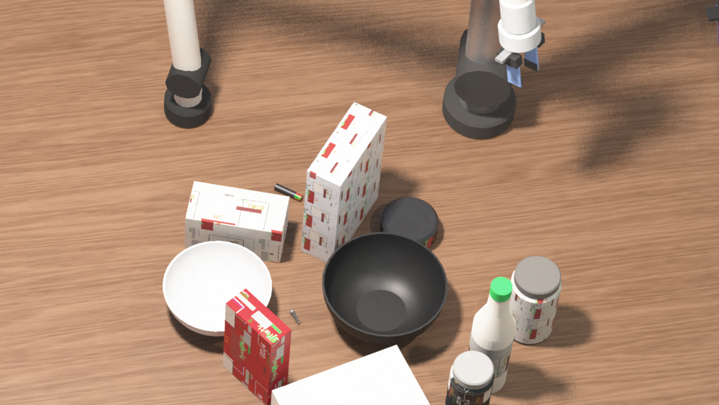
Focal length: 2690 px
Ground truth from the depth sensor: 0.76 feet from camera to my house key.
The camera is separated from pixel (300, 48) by 13.8 feet.
